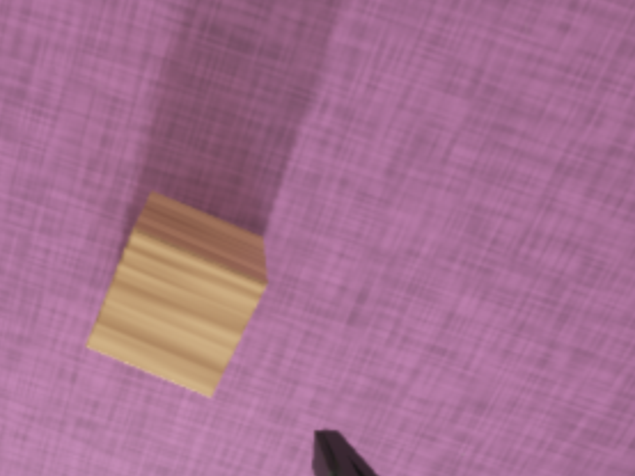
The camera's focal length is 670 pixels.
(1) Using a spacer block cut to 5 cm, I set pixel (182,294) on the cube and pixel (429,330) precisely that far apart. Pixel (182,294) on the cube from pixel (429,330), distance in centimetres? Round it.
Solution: 5 cm.
